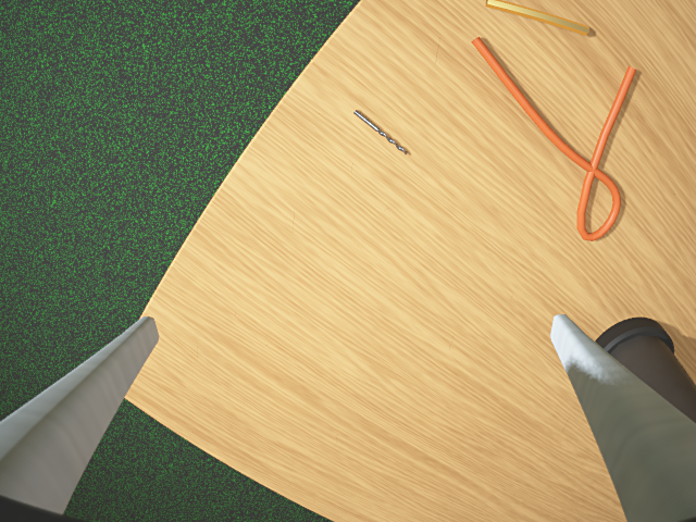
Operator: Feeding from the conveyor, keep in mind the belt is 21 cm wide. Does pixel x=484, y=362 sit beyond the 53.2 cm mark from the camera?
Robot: No.
